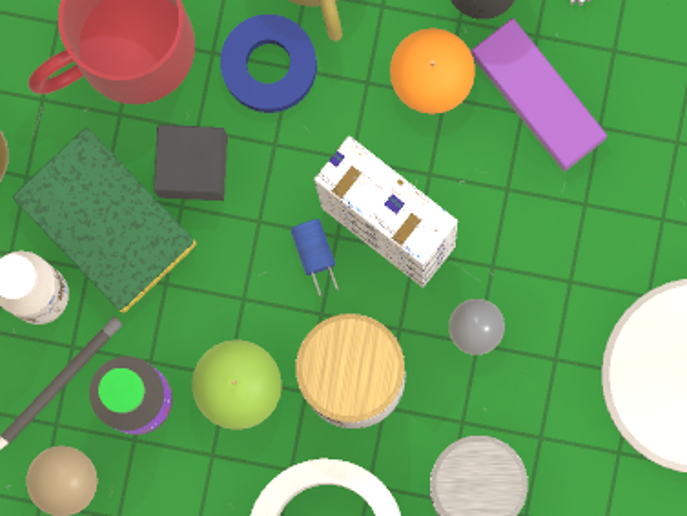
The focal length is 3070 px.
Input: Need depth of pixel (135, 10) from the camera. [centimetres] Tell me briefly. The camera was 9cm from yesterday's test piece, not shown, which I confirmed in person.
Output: Around 223cm.
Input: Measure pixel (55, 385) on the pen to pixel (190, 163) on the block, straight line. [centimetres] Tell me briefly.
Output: Straight line: 19cm.
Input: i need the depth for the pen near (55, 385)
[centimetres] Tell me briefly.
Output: Roughly 220cm from the viewpoint.
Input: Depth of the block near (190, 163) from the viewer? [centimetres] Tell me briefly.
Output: Close to 217cm.
